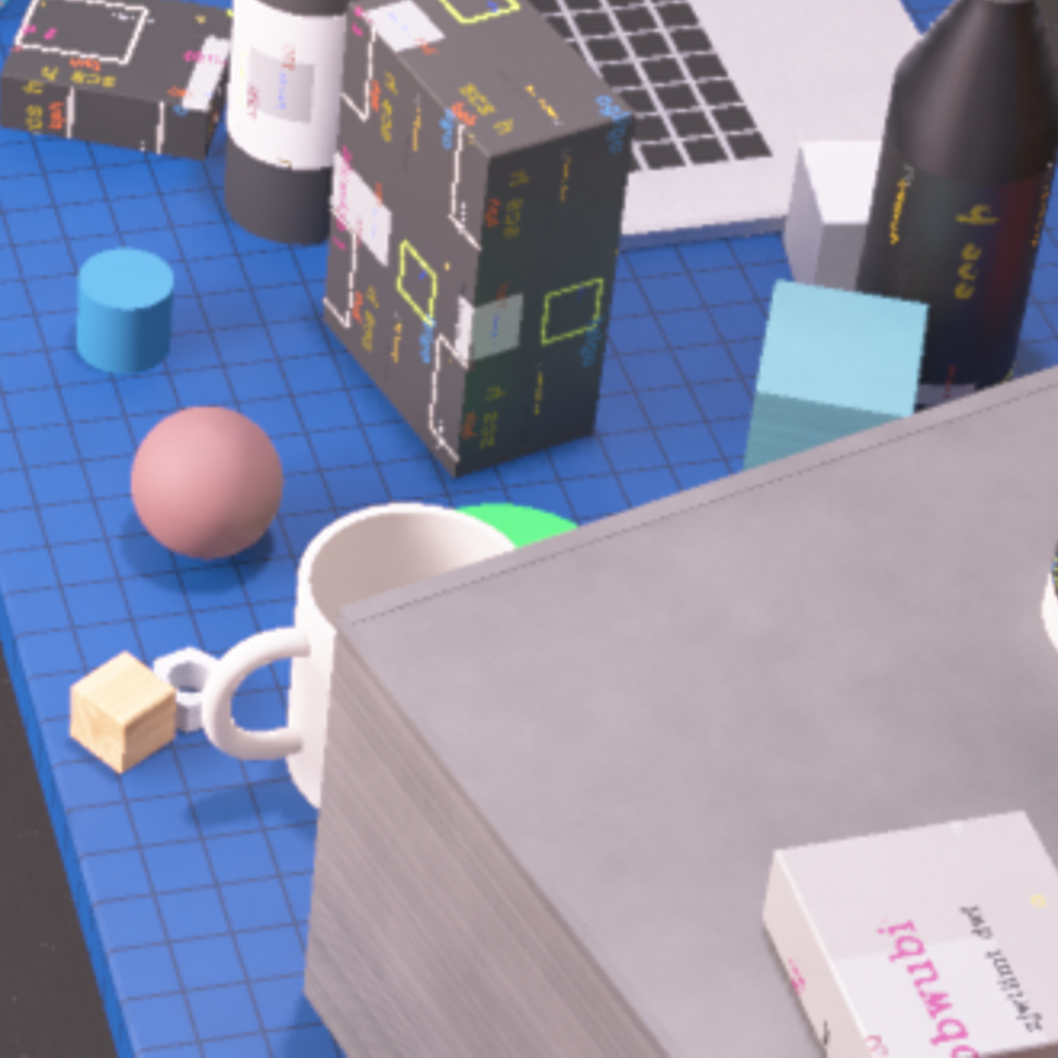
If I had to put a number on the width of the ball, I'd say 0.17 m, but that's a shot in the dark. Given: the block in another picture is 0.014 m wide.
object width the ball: 0.05 m
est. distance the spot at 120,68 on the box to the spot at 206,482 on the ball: 0.28 m
